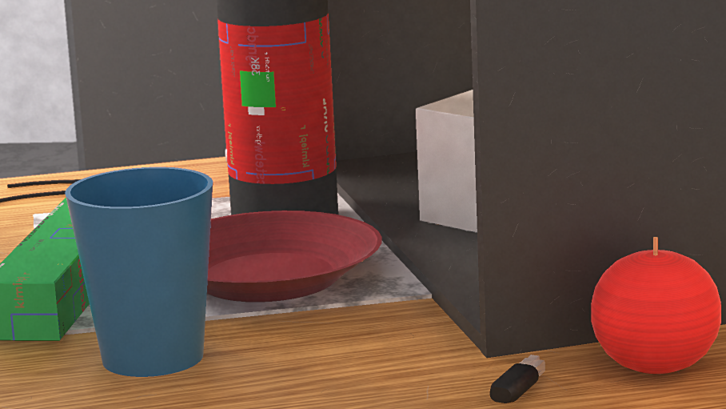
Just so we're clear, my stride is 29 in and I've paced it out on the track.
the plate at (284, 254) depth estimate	53.8 in
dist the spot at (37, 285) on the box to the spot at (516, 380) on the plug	12 in
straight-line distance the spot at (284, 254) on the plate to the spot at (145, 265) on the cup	8.9 in
